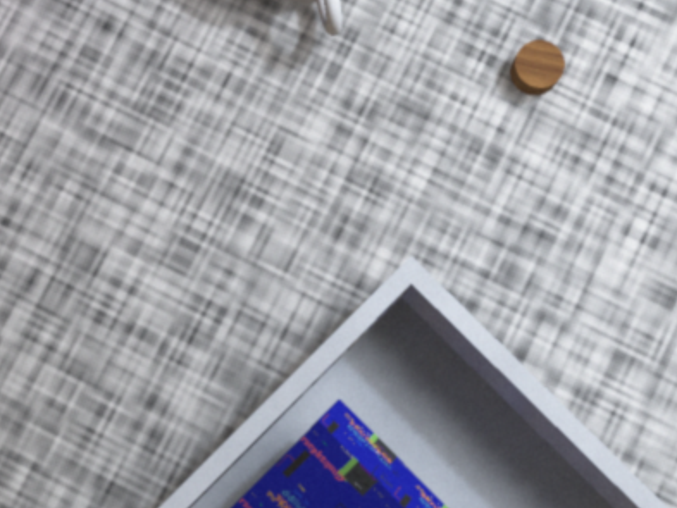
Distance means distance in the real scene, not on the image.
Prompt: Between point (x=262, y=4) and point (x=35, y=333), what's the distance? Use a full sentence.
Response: Taking depth into account, point (x=262, y=4) and point (x=35, y=333) are 10.3 inches apart.

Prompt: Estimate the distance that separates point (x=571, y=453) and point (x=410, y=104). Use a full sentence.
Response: The 3D distance between point (x=571, y=453) and point (x=410, y=104) comes to 9.6 inches.

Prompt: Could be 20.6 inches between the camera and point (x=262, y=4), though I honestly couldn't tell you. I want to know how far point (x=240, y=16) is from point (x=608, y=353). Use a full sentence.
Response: A straight line from point (x=240, y=16) to point (x=608, y=353) would be 12.7 inches long.

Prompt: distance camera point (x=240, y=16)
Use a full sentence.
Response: Seen from the camera, point (x=240, y=16) lies at a depth of 35.2 inches.

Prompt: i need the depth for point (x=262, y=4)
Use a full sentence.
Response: The distance between the lens and point (x=262, y=4) is 35.3 inches.

